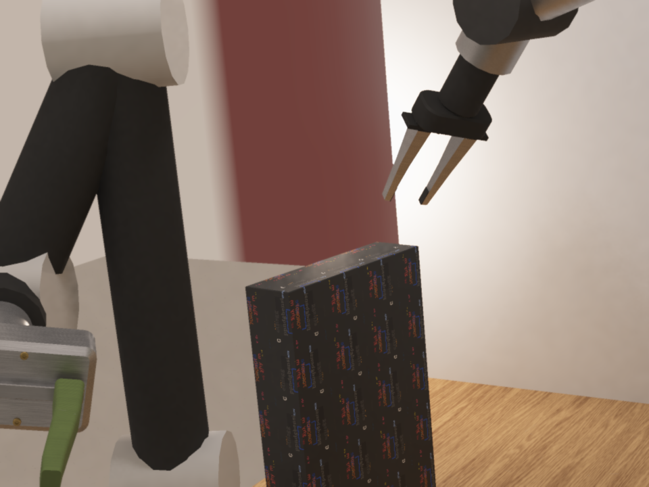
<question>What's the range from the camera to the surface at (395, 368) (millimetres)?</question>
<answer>1140</answer>
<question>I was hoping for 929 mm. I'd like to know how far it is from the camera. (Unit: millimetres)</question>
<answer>1140</answer>
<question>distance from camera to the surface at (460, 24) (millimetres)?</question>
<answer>1115</answer>
